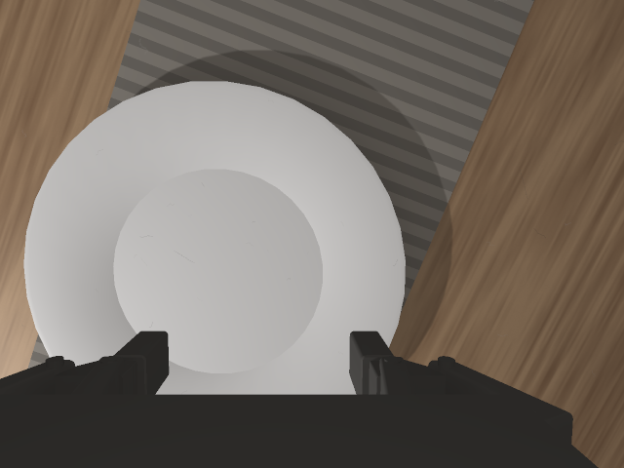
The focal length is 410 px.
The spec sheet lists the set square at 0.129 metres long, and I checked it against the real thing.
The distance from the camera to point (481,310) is 0.28 metres.
